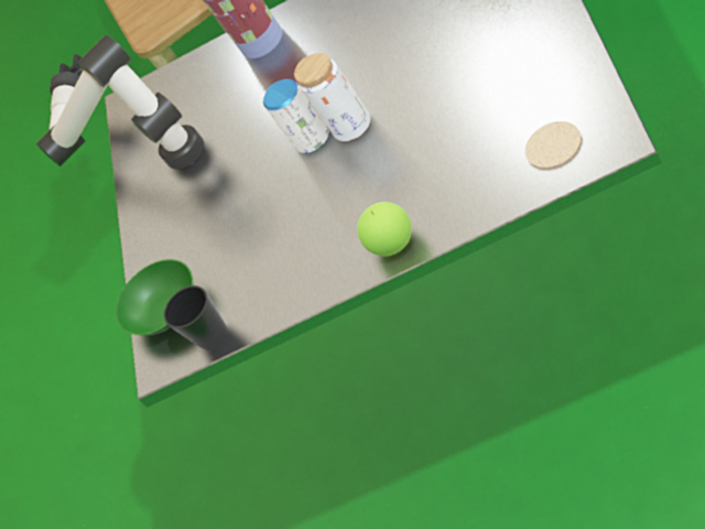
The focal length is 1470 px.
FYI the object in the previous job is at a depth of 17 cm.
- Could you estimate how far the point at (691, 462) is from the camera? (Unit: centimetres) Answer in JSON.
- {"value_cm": 261}
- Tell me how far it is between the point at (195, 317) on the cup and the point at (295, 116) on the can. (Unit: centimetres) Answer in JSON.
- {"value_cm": 37}
